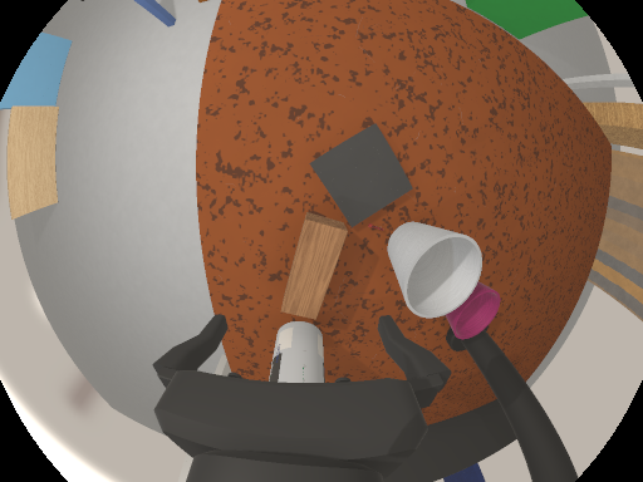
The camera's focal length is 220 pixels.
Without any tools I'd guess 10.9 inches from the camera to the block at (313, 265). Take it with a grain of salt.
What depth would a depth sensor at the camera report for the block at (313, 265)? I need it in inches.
Approx. 8.7 inches.
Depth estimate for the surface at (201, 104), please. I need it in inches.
Approx. 7.4 inches.
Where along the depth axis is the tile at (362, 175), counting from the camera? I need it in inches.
Approx. 8.6 inches.
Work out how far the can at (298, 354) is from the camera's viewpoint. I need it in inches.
Approx. 8.8 inches.
